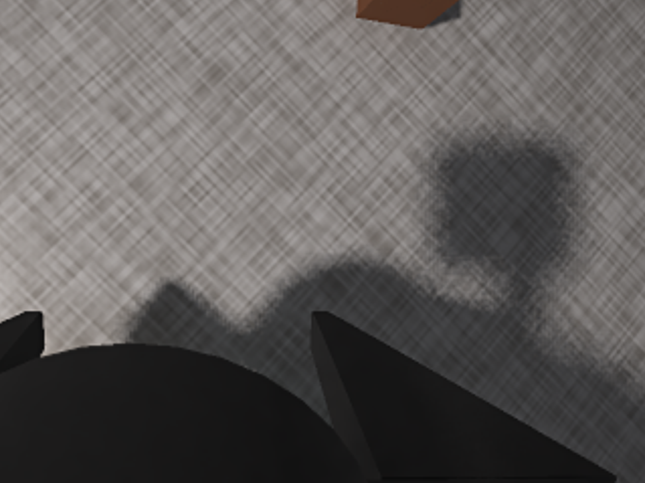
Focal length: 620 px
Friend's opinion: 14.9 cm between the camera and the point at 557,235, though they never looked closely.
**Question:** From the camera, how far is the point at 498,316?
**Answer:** approximately 26.9 cm

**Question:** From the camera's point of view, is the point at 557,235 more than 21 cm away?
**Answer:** yes

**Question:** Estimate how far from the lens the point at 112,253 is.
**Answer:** approximately 21.9 cm

